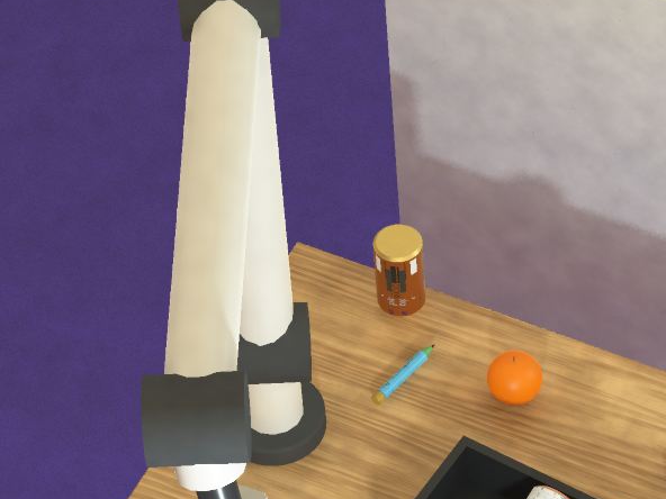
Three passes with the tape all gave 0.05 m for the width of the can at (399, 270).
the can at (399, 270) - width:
0.05 m
